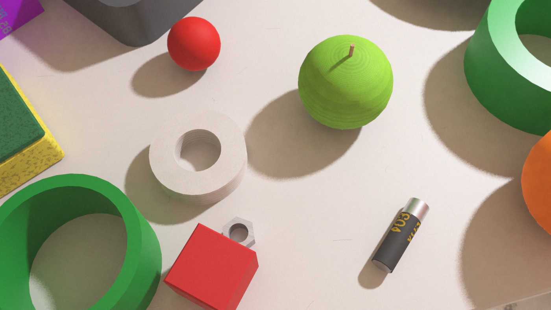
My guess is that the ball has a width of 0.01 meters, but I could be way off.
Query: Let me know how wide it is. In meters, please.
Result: 0.038 meters
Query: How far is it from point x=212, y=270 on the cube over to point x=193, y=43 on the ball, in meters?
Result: 0.162 meters
